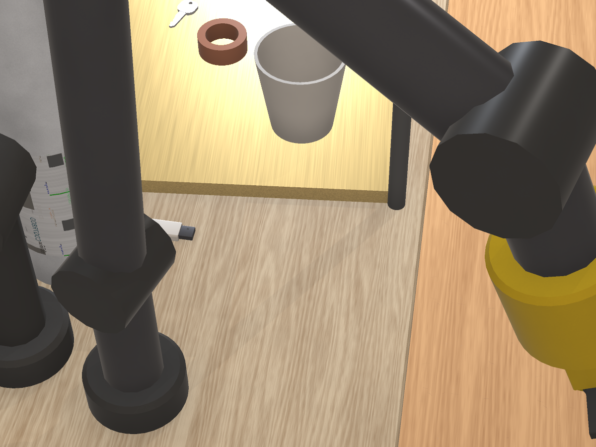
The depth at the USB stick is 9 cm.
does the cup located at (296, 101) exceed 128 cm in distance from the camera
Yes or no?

No.

